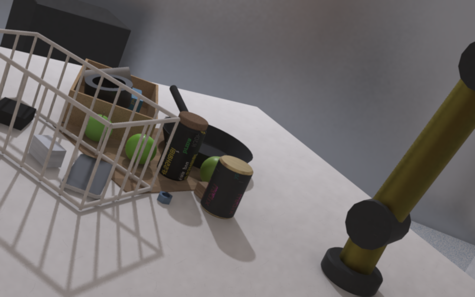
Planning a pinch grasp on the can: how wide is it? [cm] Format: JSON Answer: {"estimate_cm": 7.3}
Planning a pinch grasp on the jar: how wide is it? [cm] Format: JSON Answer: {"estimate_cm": 6.1}
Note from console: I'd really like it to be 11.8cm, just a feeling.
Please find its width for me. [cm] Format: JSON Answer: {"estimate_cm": 6.1}
